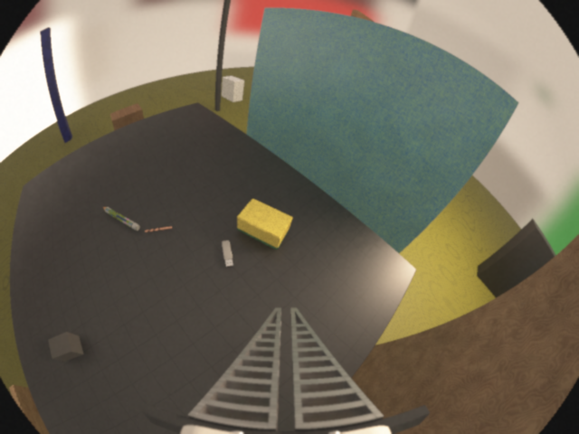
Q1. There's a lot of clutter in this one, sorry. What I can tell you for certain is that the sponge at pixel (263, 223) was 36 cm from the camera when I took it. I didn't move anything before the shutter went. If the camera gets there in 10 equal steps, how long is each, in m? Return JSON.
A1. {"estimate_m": 0.036}

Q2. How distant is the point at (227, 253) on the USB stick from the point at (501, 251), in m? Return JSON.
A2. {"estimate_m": 2.103}

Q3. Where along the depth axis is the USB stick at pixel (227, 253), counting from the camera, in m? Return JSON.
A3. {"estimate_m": 0.343}

